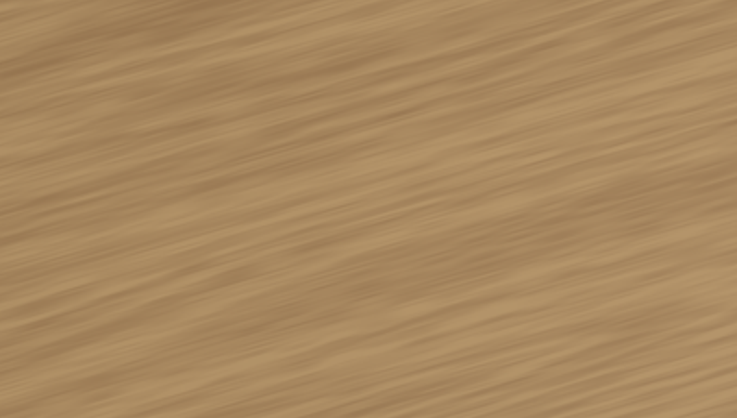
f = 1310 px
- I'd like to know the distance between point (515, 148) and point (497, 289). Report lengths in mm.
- 20 millimeters
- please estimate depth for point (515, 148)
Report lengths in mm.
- 183 millimeters
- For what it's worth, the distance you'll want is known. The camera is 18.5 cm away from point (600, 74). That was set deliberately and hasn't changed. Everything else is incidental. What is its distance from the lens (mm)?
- 185 millimeters
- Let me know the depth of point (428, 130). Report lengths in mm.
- 187 millimeters
